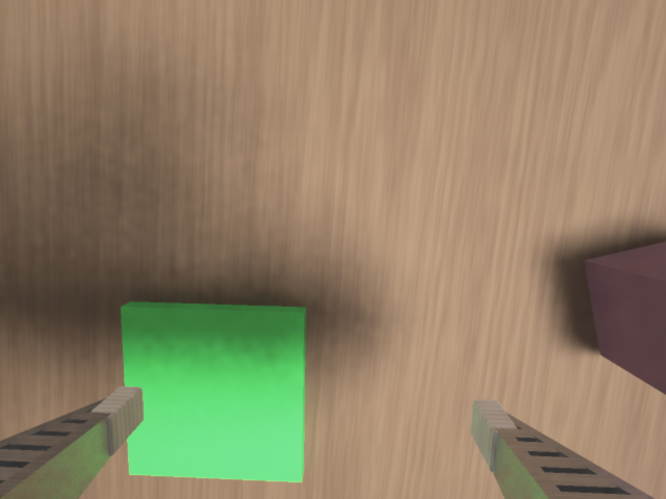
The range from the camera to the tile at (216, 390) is 161 millimetres.
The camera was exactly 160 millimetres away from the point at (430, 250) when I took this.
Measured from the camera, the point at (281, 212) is 160 millimetres away.
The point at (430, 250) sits 160 millimetres from the camera.
